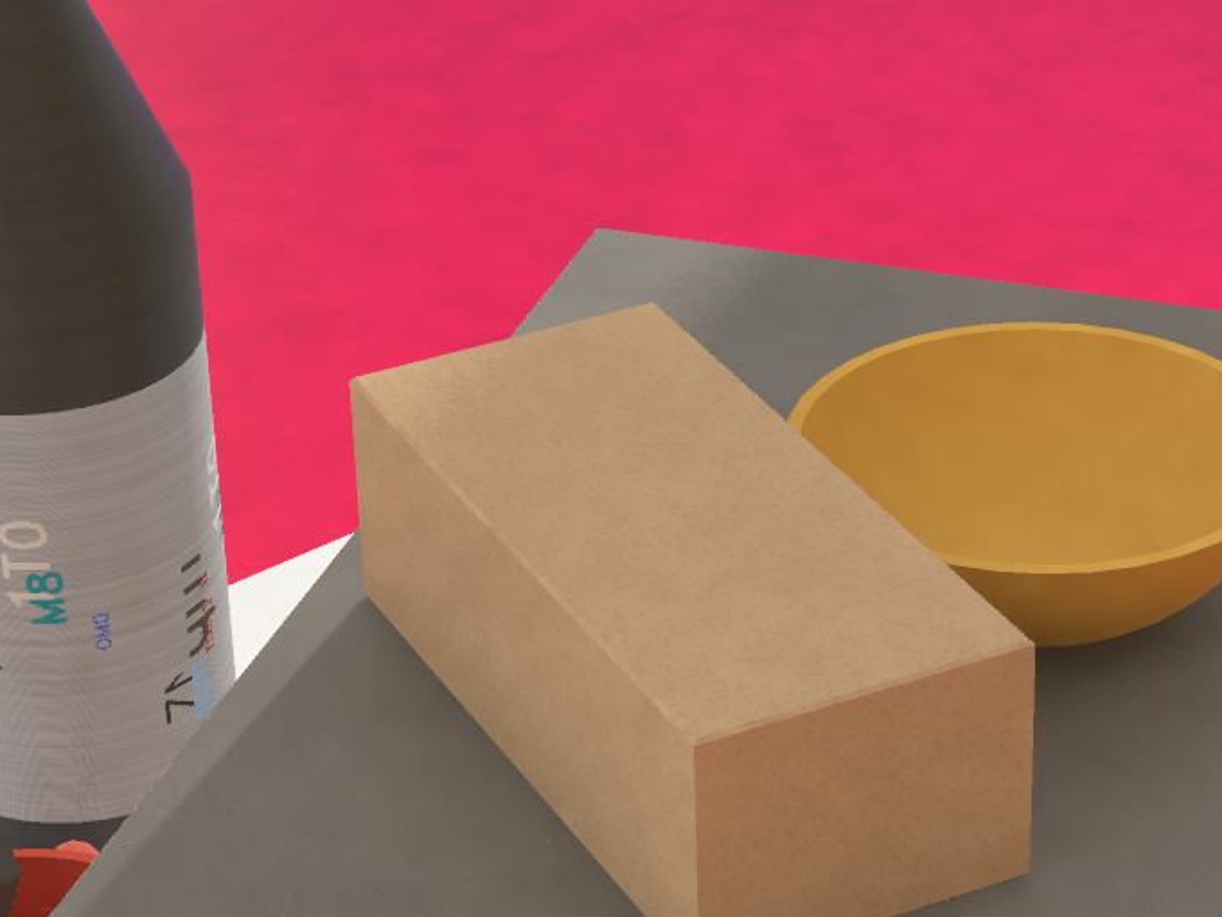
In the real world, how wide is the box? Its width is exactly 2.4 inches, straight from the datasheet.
2.4 inches.
